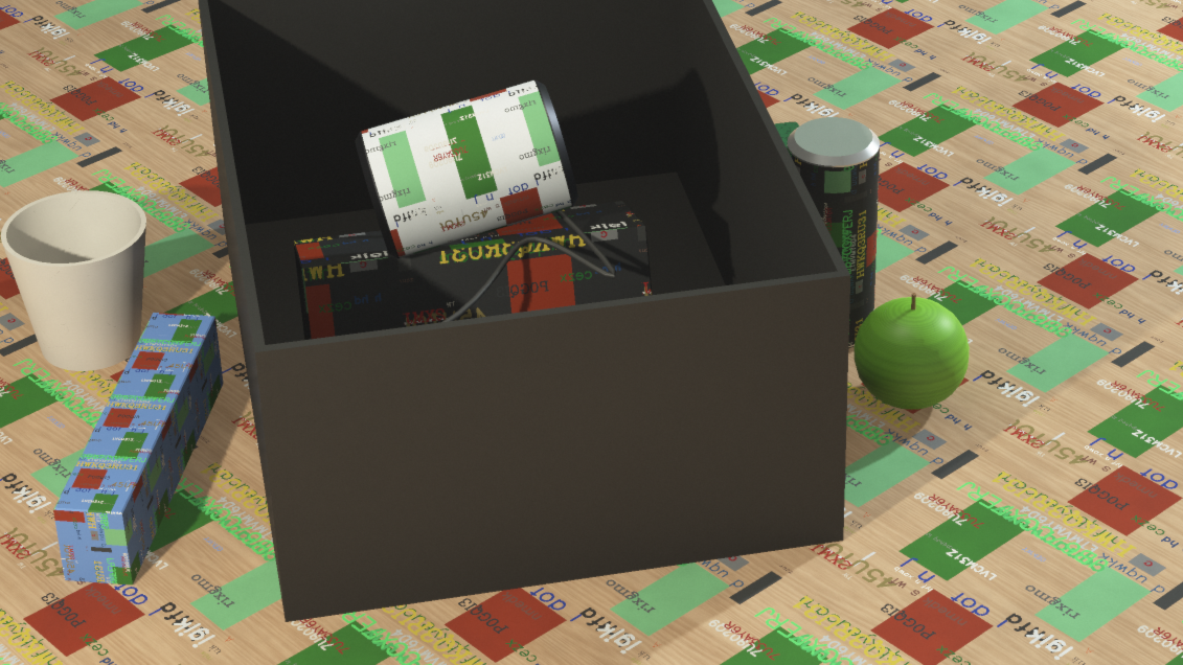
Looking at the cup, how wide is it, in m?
0.07 metres
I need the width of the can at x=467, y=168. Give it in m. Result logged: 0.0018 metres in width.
I think there's been a mix-up: it looks like 0.07 metres, not 0.0018 metres.
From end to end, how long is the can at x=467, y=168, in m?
0.11 metres
